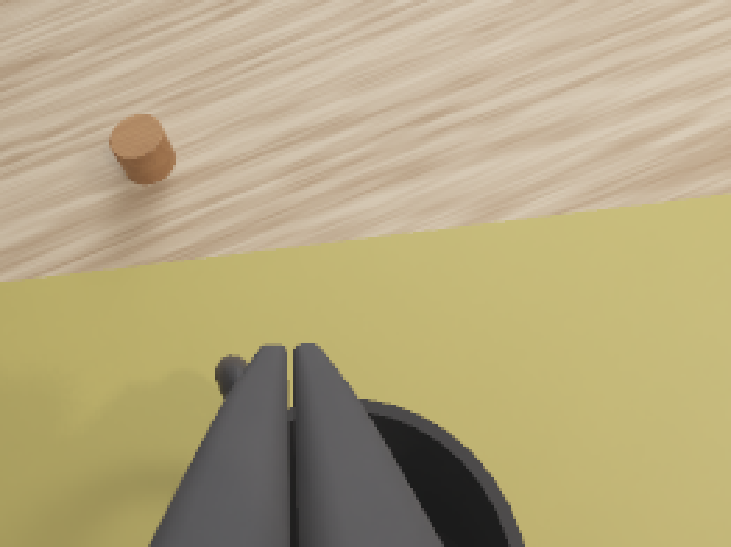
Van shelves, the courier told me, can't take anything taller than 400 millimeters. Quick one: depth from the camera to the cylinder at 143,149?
336 millimeters
